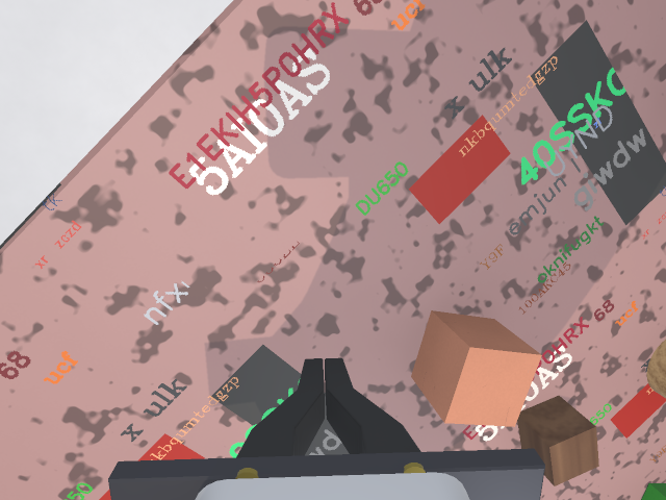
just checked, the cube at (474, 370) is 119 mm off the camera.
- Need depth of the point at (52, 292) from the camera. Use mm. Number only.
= 110
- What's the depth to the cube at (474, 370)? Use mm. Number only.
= 119
